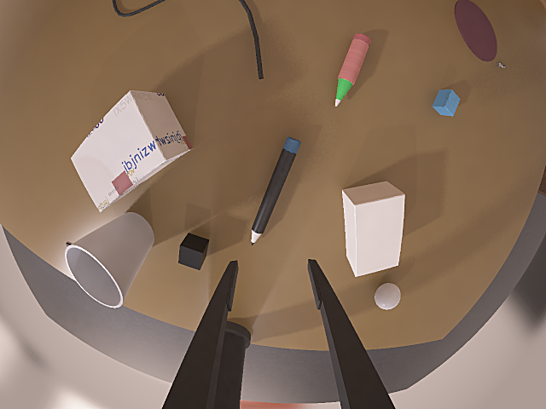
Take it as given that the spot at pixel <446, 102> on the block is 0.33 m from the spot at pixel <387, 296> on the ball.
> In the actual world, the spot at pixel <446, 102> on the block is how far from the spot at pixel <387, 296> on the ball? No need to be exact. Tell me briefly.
I get 0.33 m.
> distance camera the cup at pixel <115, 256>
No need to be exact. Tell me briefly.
Depth: 0.22 m.
